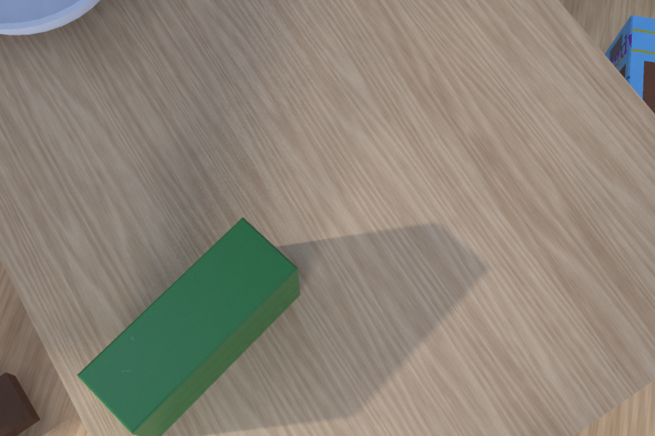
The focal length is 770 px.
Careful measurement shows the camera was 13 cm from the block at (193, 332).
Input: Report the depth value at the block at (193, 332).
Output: 13 cm, as you mentioned.
